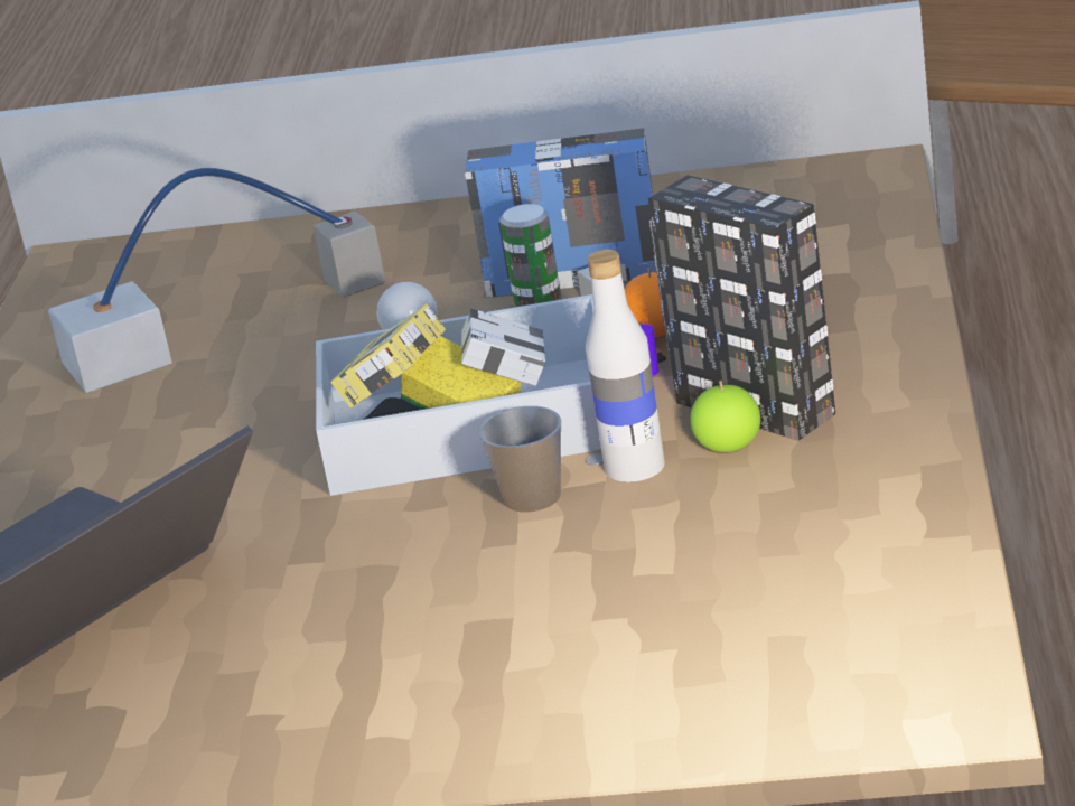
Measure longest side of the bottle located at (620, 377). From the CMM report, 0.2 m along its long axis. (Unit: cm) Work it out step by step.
Real size = 20.0 cm (from the question)
Answer: 20.0 cm
